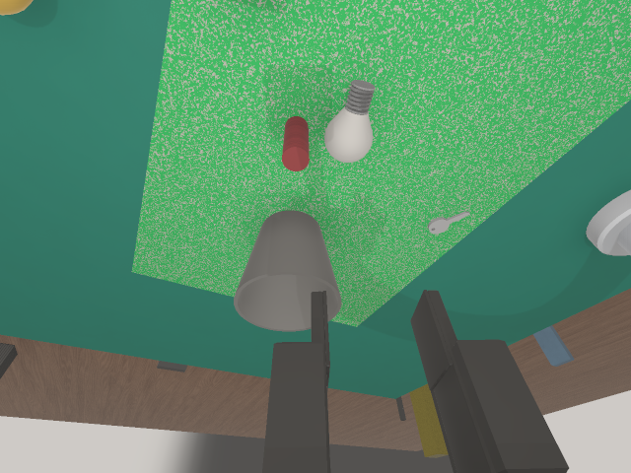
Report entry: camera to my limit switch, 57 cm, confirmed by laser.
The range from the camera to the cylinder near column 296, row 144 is 19.5 cm.
